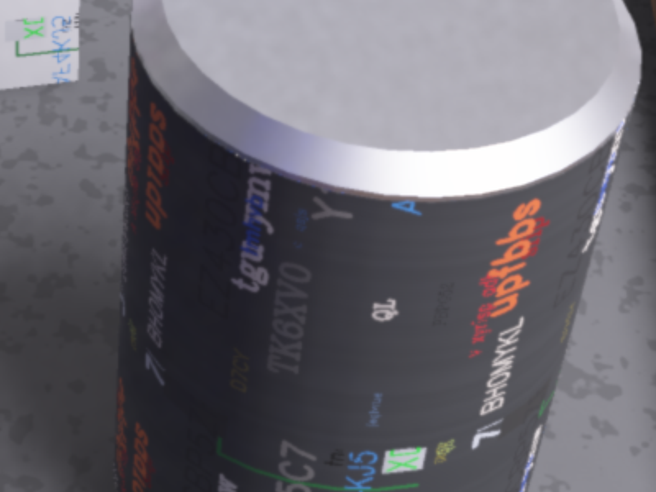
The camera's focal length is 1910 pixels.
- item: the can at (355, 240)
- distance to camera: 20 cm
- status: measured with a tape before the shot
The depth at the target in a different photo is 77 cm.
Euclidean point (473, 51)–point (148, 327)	5 cm
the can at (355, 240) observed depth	20 cm
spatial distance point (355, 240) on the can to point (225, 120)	2 cm
